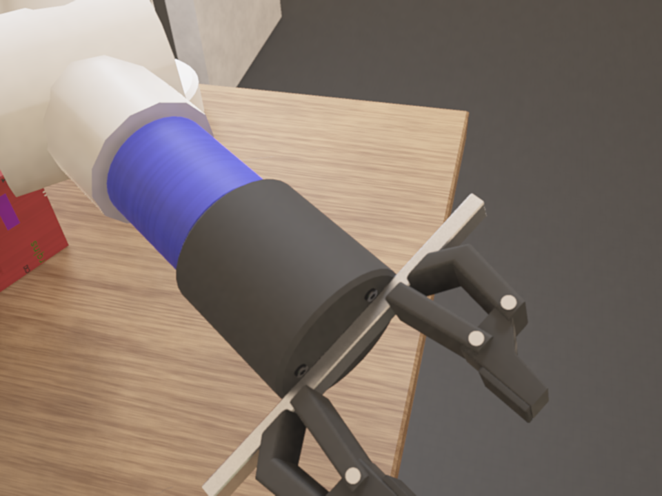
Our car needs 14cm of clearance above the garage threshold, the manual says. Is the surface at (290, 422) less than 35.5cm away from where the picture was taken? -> yes
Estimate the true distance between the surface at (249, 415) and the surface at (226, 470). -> 14.6cm or so.
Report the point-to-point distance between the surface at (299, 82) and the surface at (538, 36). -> Roughly 72.7cm in a straight line.
